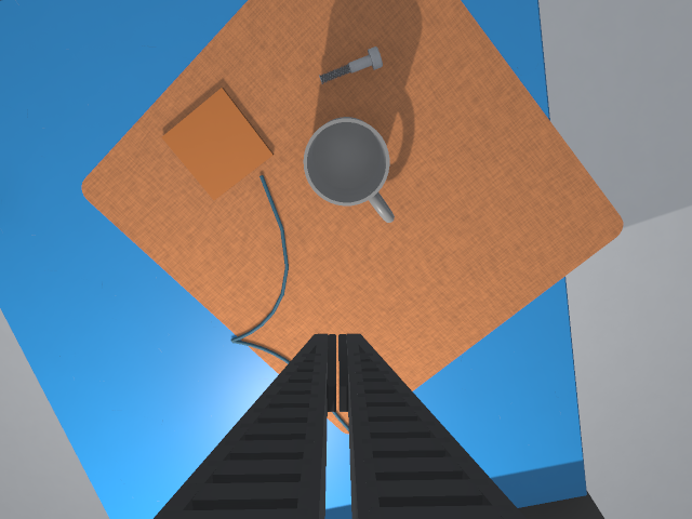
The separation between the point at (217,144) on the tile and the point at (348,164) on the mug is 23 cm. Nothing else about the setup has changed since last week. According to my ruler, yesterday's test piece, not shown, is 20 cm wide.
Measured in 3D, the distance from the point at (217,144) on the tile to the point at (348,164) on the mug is 23 cm.
